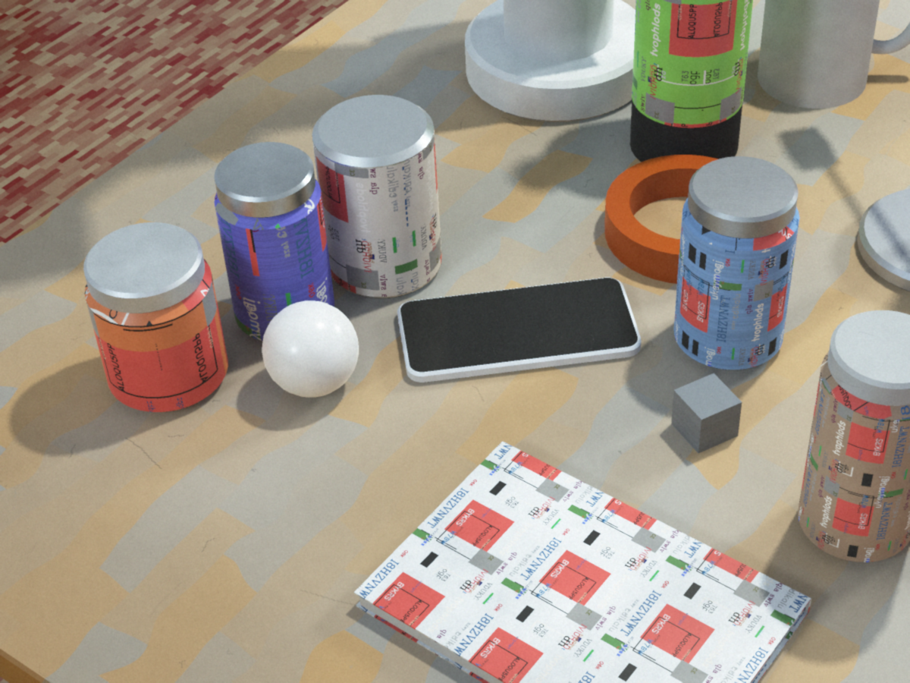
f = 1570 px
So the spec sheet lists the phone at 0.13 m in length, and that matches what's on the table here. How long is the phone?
0.13 m

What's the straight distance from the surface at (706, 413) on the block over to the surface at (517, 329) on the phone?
about 0.13 m

